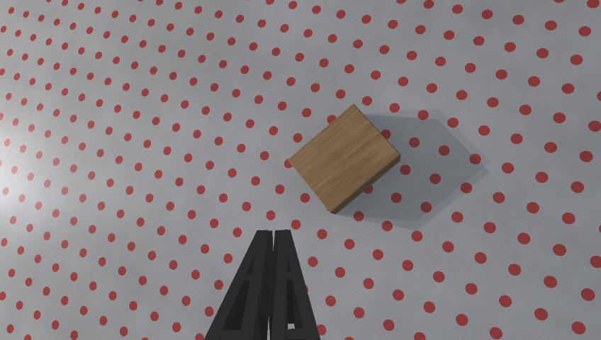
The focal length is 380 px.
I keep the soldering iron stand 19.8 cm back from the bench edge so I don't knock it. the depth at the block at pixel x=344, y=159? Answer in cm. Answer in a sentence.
It's about 19.9 cm away.
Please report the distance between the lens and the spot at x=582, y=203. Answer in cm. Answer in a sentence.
It's about 18.8 cm away.
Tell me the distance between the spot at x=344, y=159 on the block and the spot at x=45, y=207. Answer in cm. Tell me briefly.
Around 21.1 cm.
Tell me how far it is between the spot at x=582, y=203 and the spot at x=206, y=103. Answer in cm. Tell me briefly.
Straight line: 21.6 cm.
